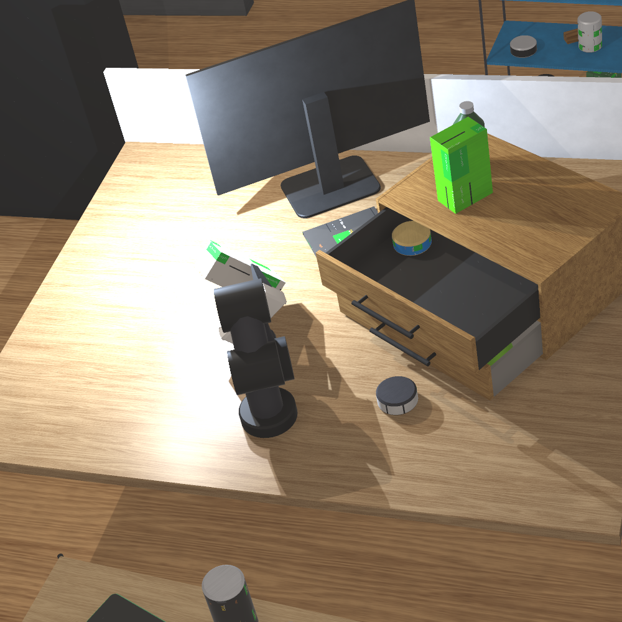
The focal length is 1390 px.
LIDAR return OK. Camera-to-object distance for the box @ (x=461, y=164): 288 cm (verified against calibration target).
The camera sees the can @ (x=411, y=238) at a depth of 302 cm.
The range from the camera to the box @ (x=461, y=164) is 288 cm.
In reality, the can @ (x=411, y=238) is 8 cm wide.
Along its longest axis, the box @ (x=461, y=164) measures 18 cm.
